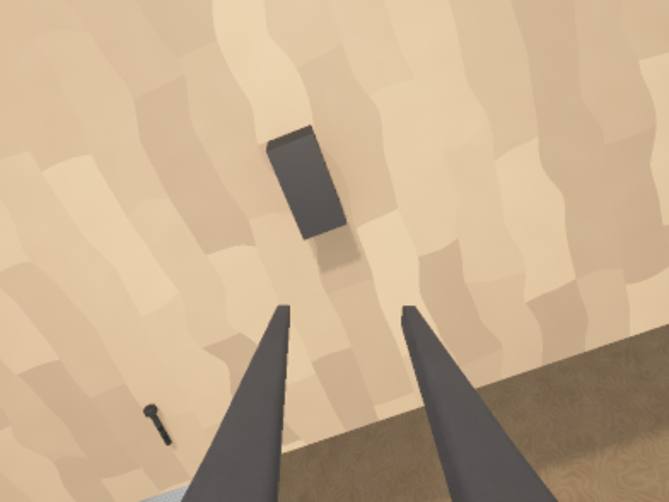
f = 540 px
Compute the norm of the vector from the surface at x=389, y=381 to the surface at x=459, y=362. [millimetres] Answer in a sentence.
They're about 42 mm apart.
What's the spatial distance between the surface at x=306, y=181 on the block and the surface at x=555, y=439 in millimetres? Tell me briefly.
Close to 598 mm.
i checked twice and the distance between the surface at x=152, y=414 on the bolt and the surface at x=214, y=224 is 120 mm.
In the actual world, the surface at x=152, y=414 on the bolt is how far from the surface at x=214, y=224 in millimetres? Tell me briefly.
Straight line: 120 mm.
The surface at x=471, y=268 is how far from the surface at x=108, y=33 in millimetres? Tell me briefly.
Straight line: 206 mm.
